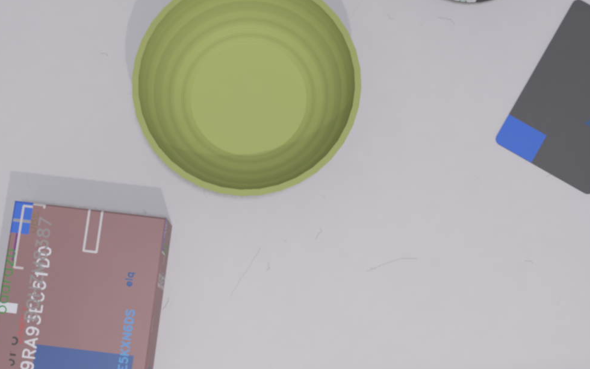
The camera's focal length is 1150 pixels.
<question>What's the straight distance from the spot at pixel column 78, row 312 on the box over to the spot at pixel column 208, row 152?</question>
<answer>0.099 m</answer>
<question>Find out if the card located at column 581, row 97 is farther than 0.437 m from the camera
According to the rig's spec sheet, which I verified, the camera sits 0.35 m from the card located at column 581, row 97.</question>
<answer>no</answer>
